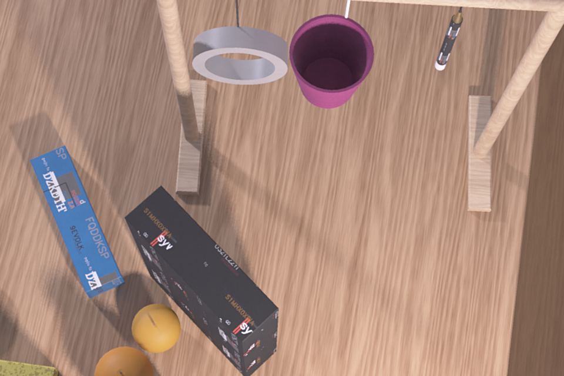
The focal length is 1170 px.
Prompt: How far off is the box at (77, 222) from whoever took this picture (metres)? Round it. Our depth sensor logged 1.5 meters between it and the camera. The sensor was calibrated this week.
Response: The distance from the camera to the box at (77, 222) is 1.5 meters.

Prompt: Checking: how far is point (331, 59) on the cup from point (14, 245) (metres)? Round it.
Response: The direct distance between point (331, 59) on the cup and point (14, 245) works out to 0.5 meters.

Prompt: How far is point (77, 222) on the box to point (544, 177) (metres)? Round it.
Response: From point (77, 222) on the box to point (544, 177) it is 1.3 meters.

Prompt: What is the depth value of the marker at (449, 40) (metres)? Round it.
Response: The distance from the camera to the marker at (449, 40) is 1.2 meters.

